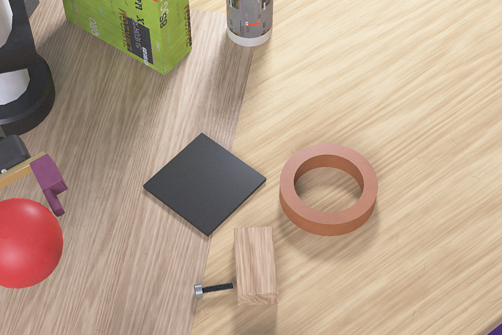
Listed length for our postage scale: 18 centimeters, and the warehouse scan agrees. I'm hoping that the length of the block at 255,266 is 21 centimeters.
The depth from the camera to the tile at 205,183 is 115.4 centimeters.
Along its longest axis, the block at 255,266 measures 8.3 centimeters.
